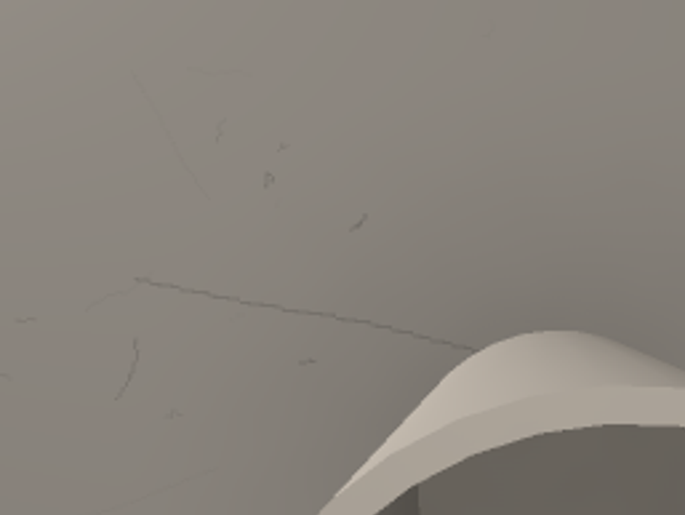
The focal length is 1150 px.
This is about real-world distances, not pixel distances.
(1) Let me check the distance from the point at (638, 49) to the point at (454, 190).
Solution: 1.3 inches
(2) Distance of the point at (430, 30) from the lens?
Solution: 6.4 inches
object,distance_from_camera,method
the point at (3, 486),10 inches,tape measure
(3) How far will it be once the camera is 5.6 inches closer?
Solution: 4.4 inches
